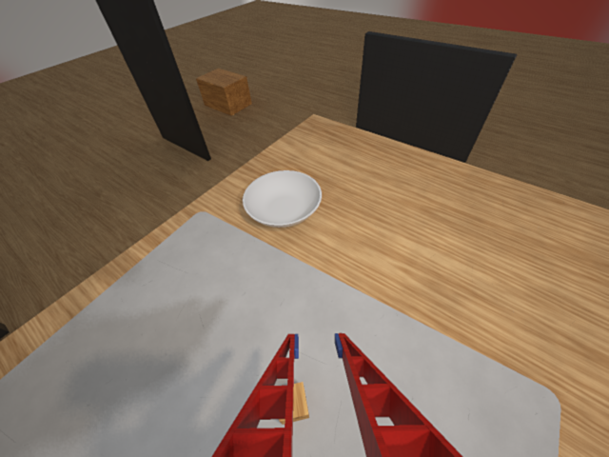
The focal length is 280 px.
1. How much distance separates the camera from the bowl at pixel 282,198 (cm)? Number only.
51.7
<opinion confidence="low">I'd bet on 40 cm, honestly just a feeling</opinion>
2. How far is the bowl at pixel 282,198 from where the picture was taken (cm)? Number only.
51.7
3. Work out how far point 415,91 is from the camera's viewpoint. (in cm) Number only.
153.6
